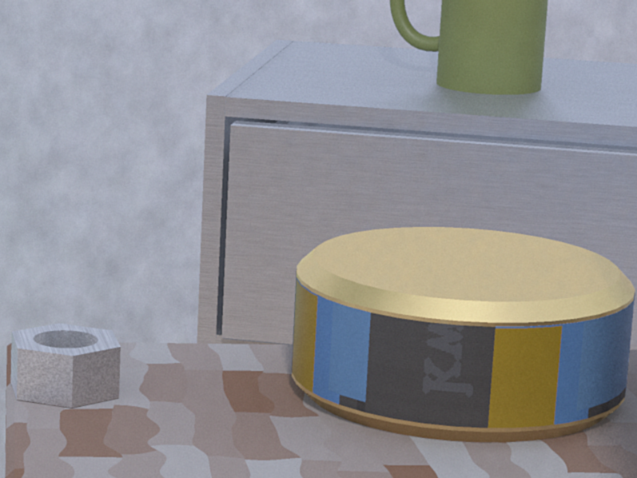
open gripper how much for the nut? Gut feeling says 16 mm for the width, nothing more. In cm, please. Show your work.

Depth ≈ 56.1 cm
Opposite edges: (11, 365), (119, 365)
Size in the image = 119 - 11 = 108 px
Focal length ≈ 2270 px
Actual size = depth · size in the image / focal length = 56.1 · 108 / 2270 = 2.7 cm
